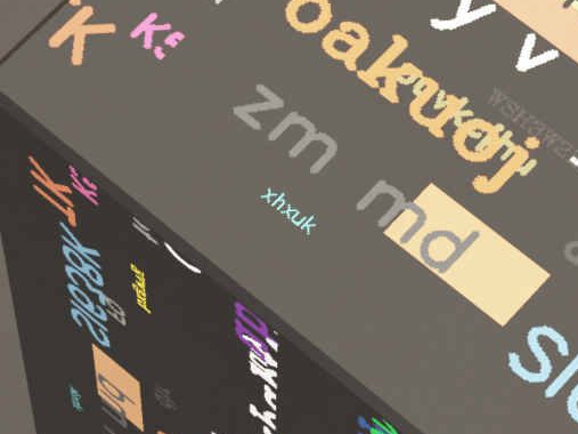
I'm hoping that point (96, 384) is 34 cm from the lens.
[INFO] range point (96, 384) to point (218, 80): 5 cm
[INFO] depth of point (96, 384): 28 cm
